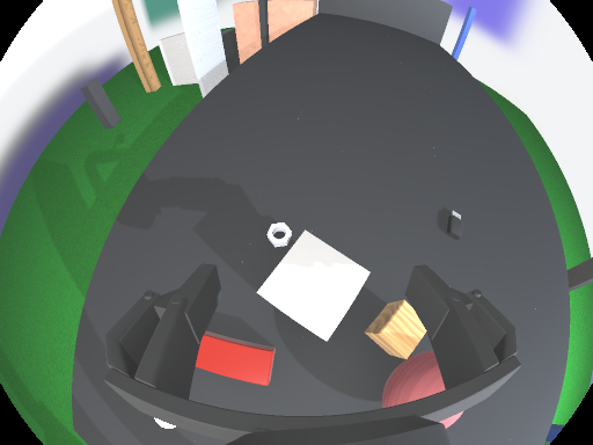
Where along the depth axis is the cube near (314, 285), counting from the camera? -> Around 12.6 centimeters.
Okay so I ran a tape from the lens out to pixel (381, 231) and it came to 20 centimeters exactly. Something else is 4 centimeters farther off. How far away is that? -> That comes to 24 centimeters.
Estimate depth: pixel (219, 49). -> That's 103 centimeters.
